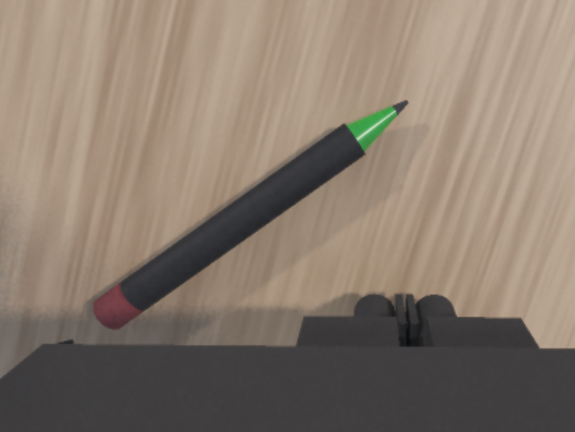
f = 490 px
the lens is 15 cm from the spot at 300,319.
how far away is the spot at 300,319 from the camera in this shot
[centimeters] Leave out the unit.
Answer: 15
